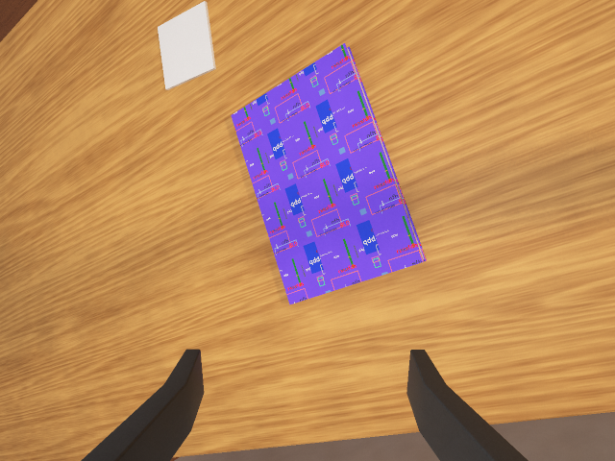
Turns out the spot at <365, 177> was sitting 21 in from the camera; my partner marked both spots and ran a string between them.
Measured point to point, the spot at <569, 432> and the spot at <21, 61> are 61.9 in apart.
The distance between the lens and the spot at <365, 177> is 21 in.
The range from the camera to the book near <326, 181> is 22.1 in.
